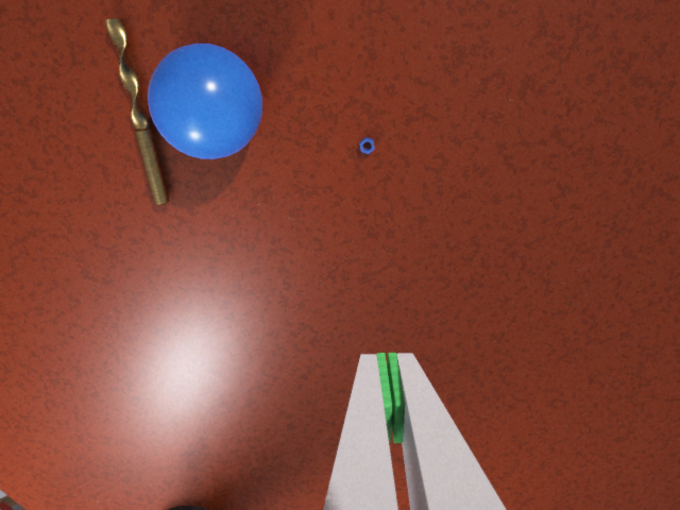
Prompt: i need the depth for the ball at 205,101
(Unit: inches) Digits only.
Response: 10.3

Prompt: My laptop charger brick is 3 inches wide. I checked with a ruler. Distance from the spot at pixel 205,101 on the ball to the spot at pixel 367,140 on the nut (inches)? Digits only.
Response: 4.5

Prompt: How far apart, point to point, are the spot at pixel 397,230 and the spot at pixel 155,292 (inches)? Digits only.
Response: 8

